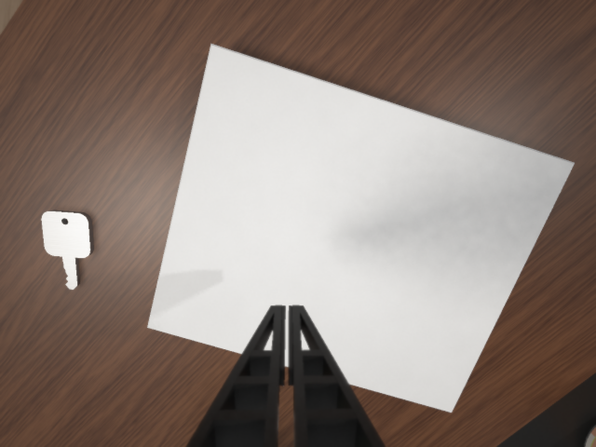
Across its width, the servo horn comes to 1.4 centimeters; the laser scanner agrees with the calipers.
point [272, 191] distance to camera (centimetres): 17
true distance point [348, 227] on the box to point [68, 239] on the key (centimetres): 16
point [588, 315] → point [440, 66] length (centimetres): 18
